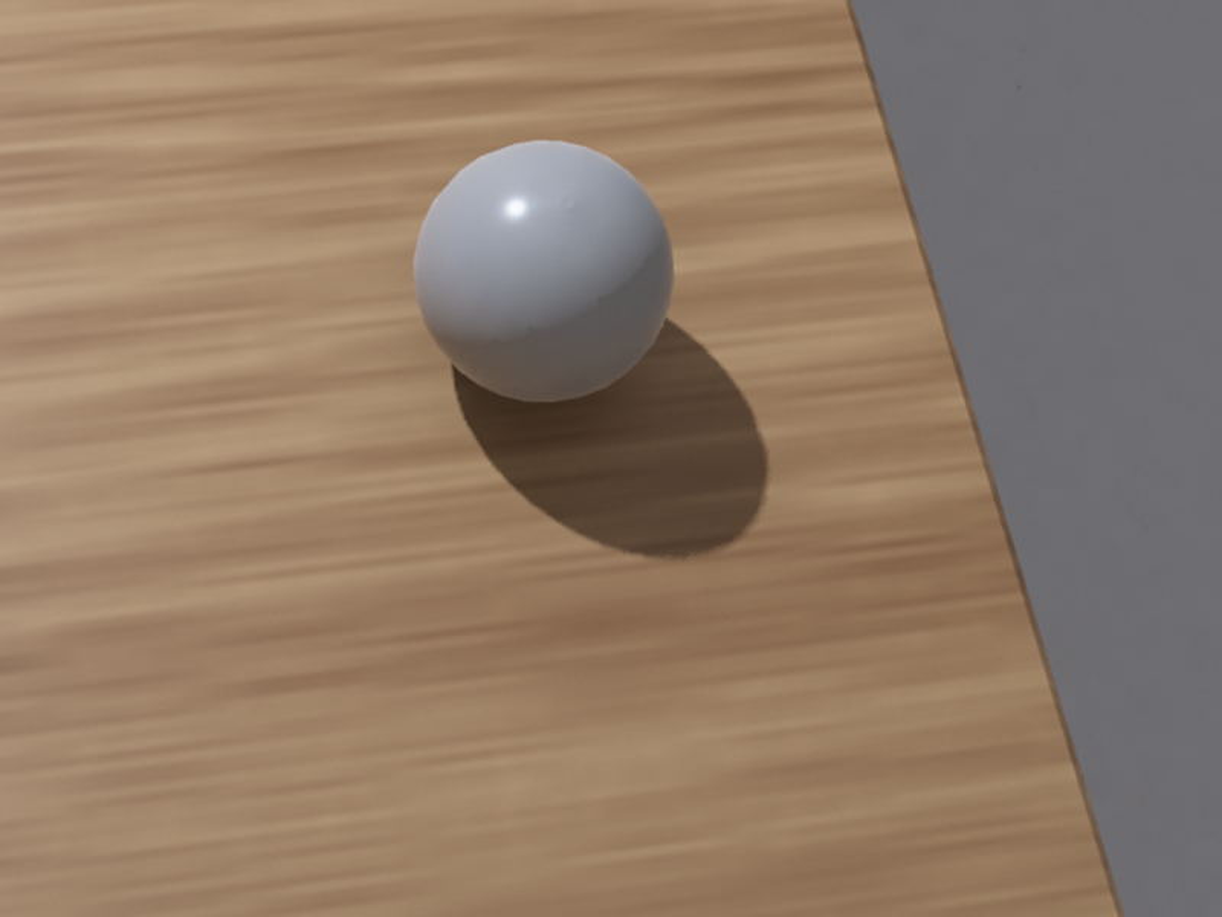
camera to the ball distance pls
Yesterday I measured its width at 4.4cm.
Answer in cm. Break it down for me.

Real size = 4.4 cm (from the question)
Endpoints: (452, 179), (636, 363)
Size in the image = √((636 − 452)² + (363 − 179)²) = 260 px
Focal length ≈ 5160 px
Depth = focal length × real size ÷ size in the image = 5160 × 4.4 ÷ 260 = 87.3 cm
